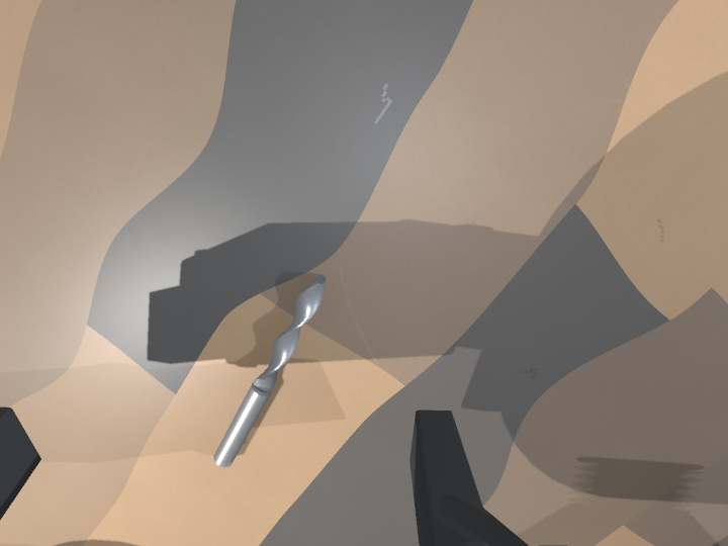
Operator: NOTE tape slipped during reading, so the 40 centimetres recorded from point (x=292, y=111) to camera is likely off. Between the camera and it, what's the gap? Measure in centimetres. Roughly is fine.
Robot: 11 centimetres.
